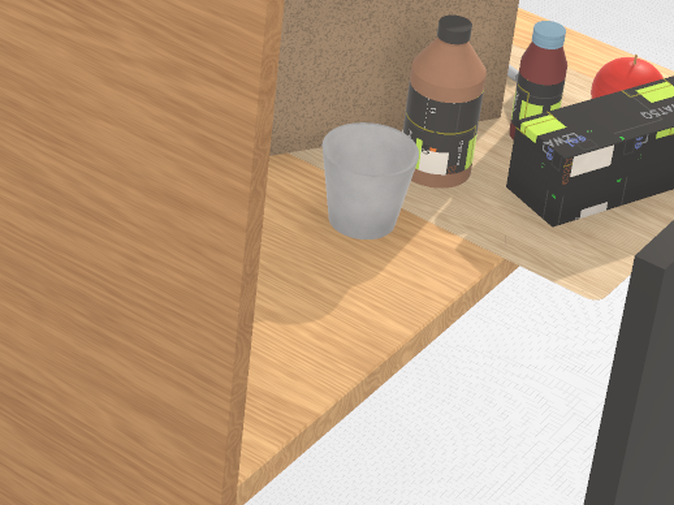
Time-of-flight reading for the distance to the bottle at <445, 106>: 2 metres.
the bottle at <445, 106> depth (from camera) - 2 metres.
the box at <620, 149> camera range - 2 metres.
